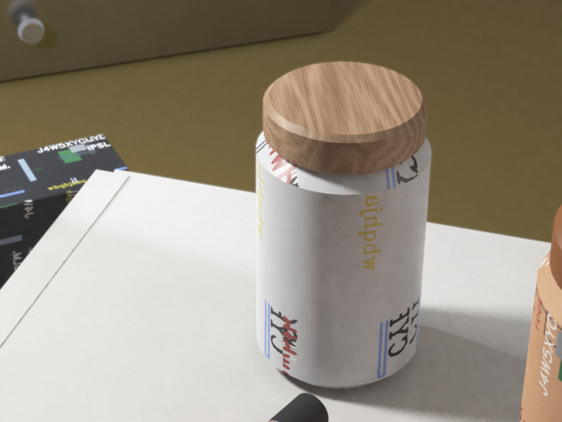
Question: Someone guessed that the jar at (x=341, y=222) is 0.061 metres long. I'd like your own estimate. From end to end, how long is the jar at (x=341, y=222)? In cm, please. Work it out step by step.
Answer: Distance from the camera ≈ 51.4 cm
Opposite edges: (343, 62), (343, 388)
Size in pixels = 388 - 62 = 326 px
Focal length ≈ 1460 px
Physical size = distance from the camera × size in pixels / focal length = 51.4 × 326 / 1460 = 11.5 cm
